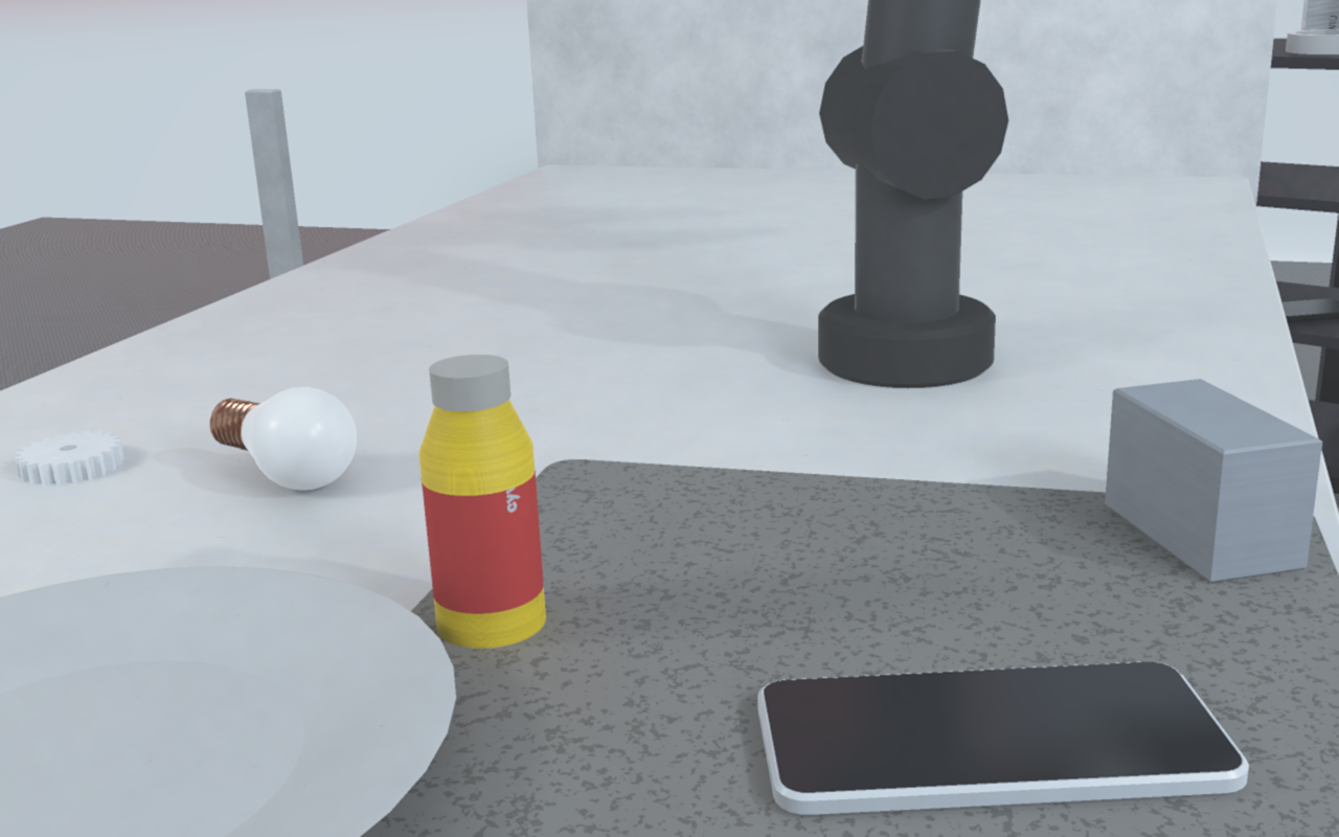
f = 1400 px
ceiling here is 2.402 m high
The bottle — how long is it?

0.114 m

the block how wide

0.095 m

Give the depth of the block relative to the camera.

0.564 m

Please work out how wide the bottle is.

0.043 m

